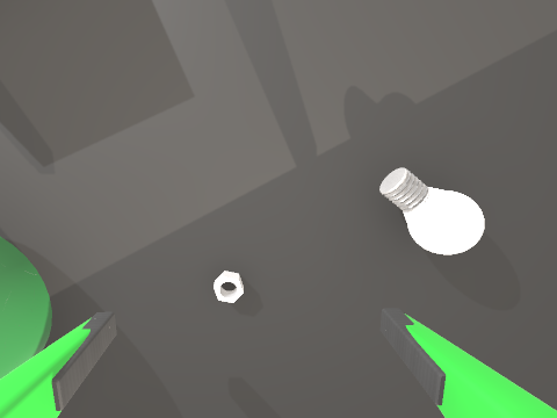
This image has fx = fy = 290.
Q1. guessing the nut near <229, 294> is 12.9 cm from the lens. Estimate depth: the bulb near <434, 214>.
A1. ~12.4 cm

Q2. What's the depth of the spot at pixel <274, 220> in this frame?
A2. ~14.1 cm

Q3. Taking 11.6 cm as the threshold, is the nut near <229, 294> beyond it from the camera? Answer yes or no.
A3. yes

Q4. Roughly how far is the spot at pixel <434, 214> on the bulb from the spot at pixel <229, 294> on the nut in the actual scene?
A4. ~9.7 cm

